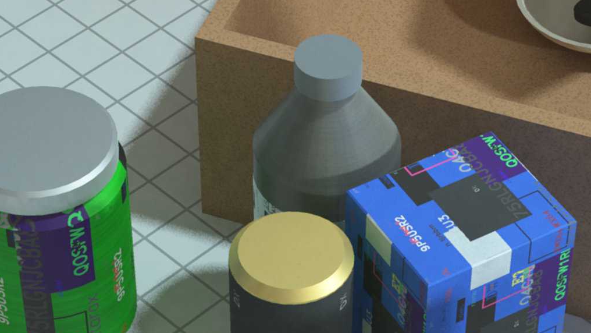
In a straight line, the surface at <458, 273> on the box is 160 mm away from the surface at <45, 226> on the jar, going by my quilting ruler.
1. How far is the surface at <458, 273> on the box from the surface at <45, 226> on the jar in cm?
16 cm.
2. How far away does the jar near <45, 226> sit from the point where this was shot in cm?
77.9 cm.
